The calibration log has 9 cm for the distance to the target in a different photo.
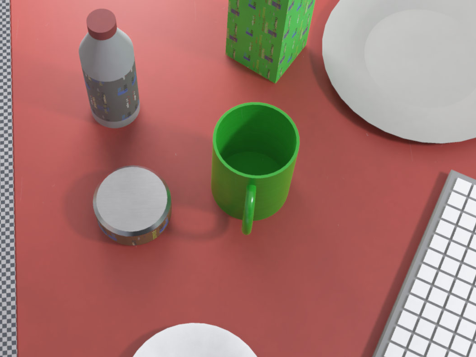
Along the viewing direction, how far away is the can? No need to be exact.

89 cm

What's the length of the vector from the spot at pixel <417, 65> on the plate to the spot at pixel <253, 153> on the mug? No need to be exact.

24 cm

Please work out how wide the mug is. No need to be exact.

9 cm

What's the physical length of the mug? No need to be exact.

13 cm

